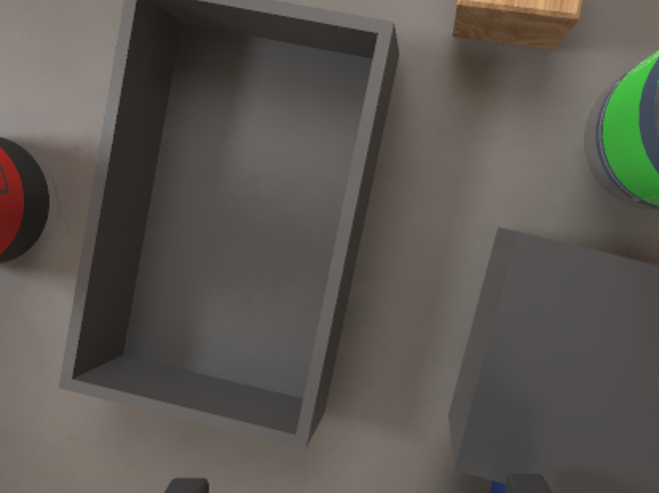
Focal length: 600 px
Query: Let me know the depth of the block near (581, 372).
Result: The depth is 16.5 centimeters.
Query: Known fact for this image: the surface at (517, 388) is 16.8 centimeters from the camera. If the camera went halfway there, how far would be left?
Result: Going by the figure you gave, it's 8.4 centimeters.
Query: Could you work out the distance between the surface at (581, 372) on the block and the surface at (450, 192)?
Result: I get 7.9 centimeters.
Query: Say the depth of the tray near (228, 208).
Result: 22.5 centimeters from the camera.
